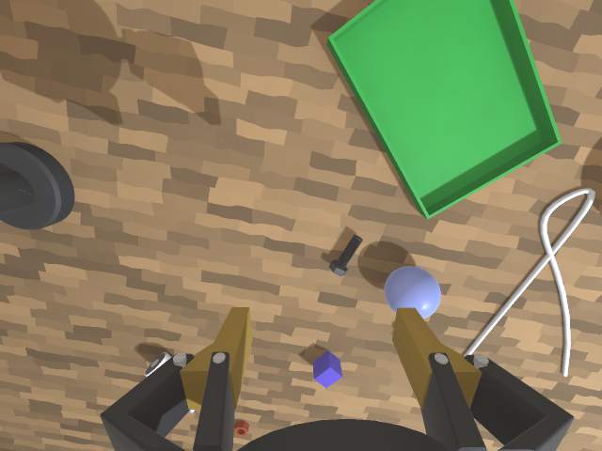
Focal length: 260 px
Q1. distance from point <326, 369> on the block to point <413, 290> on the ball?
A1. 6.1 inches

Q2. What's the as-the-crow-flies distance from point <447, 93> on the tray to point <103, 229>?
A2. 15.2 inches

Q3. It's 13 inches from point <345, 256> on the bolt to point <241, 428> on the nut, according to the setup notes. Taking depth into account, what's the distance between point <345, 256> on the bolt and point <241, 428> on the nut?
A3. 13 inches

